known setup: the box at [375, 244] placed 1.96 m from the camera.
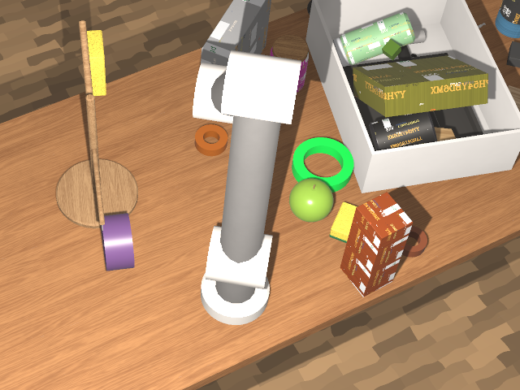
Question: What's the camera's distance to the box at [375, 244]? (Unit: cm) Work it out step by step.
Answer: Distance: about 196.0 cm (your figure)
Answer: 196.0 cm
